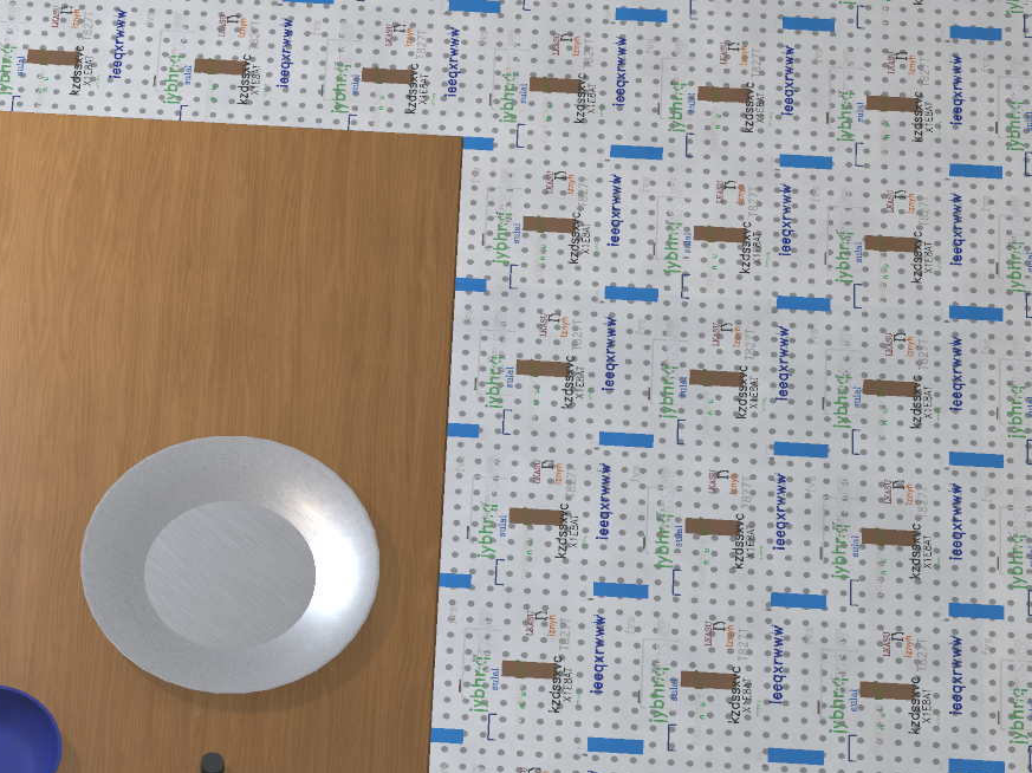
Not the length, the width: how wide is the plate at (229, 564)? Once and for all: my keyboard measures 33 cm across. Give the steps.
Depth ~ 488.7 cm
Opposite edges: (80, 564), (378, 564)
Size in the image = 378 - 80 = 298 px
Focal length ~ 5810 px
Physical size = depth * size in the image / focal length = 488.7 * 298 / 5810 = 25.1 cm
